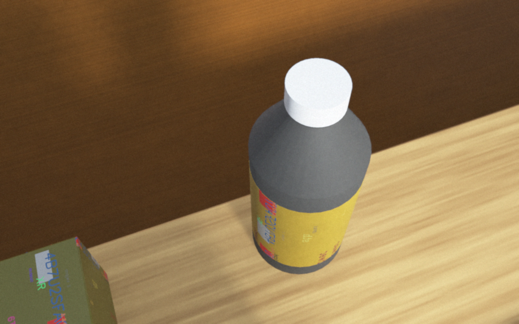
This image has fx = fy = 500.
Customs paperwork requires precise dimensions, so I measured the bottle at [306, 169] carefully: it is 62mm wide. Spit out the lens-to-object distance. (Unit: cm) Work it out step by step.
Actual size: about 6.2 cm, as given
Endpoints: (248, 146), (361, 184)
Size in pixels = sqrt((361 - 248)^2 + (184 - 146)^2) = 119 px
Distance from the camera = focal length * actual size / size in pixels = 500 * 6.2 / 119 = 26.1 cm
